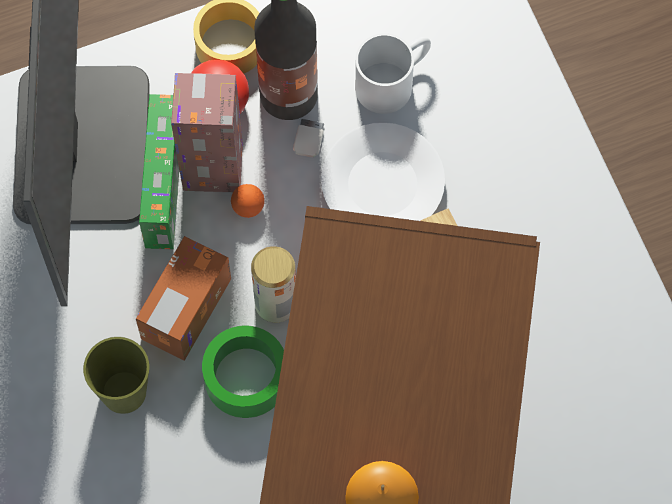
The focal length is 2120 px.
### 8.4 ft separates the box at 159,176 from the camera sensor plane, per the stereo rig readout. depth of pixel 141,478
roughly 8.2 ft

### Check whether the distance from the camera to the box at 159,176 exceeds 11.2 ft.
no

